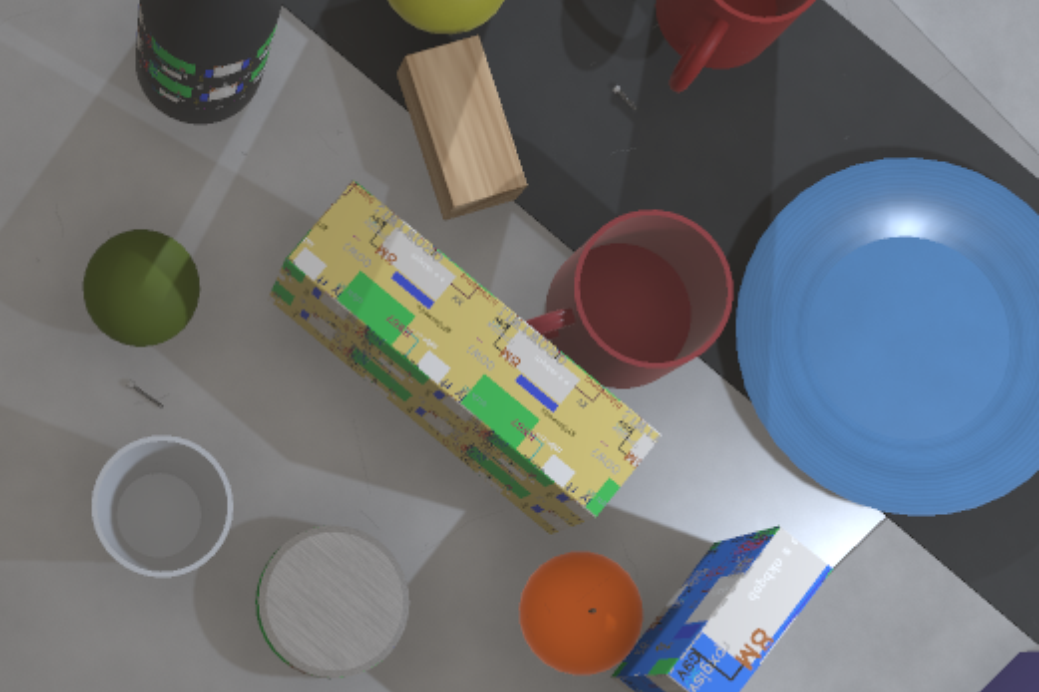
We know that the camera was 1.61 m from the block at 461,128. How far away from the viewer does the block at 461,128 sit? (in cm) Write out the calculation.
Distance = 161.0 cm, as given
No estimate is needed, so the answer is 161.0 cm.
